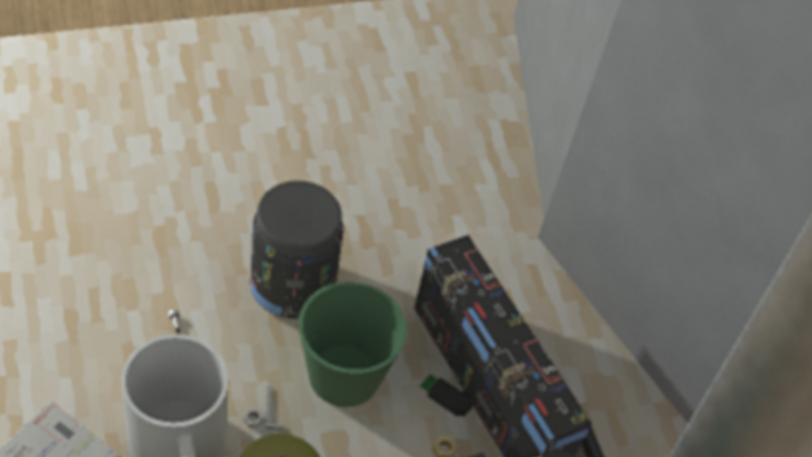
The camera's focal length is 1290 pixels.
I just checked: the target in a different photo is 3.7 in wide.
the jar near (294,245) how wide 2.7 in
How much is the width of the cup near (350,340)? 3.2 in
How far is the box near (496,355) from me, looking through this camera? 37.8 in
